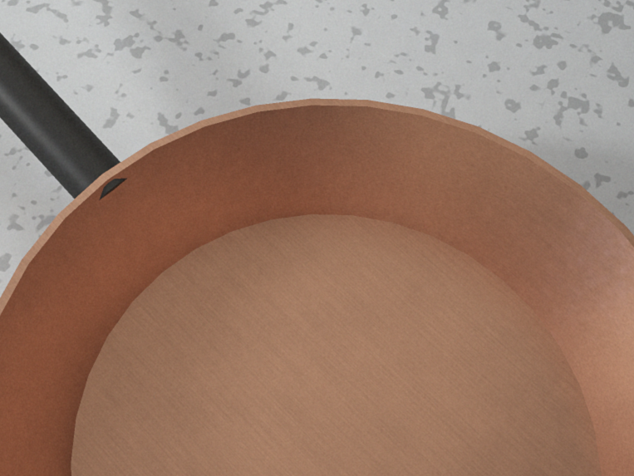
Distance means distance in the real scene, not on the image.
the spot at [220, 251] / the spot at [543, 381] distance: 0.13 metres
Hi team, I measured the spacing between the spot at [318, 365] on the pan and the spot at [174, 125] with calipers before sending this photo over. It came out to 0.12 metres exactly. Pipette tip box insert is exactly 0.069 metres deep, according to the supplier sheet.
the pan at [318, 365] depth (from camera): 0.32 metres
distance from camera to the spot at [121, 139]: 0.362 metres
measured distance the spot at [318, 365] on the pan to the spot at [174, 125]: 0.12 metres
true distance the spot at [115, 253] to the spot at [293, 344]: 0.073 metres
